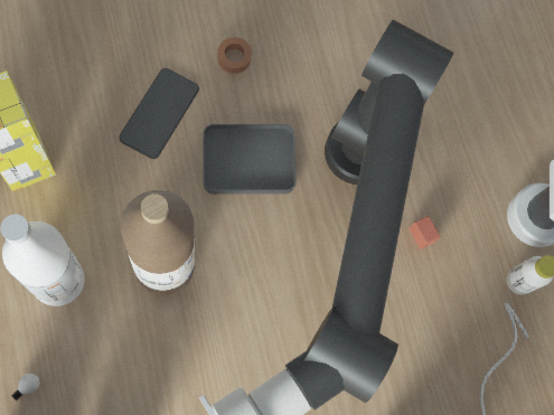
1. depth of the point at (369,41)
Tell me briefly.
1346 mm, roughly.
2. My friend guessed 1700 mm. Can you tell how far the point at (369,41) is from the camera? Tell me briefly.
The camera is 1346 mm from the point at (369,41).
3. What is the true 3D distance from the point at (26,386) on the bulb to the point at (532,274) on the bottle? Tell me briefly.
The distance is about 716 mm.
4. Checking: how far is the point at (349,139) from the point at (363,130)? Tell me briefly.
~26 mm
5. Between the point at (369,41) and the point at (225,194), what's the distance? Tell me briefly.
About 351 mm apart.
